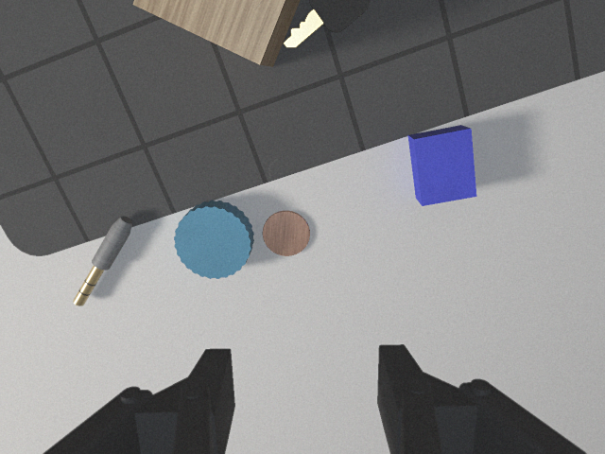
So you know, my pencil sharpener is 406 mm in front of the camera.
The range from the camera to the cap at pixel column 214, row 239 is 234 mm.
